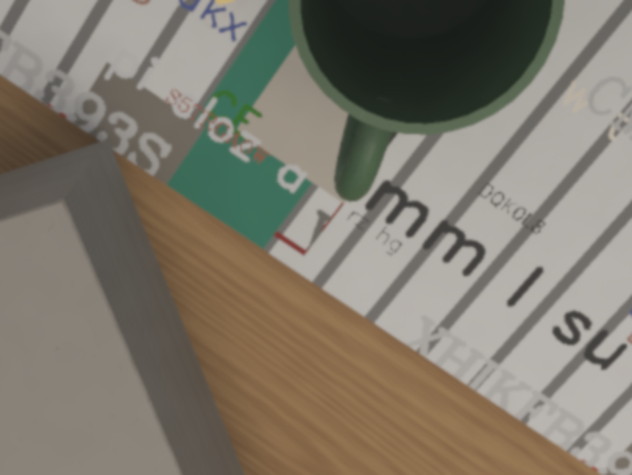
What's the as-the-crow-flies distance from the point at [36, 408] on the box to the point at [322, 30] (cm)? 16.6 cm.
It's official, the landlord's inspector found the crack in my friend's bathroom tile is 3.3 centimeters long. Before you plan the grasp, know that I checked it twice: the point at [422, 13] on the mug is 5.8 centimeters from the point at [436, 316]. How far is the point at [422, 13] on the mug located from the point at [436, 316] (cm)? 5.8 cm.
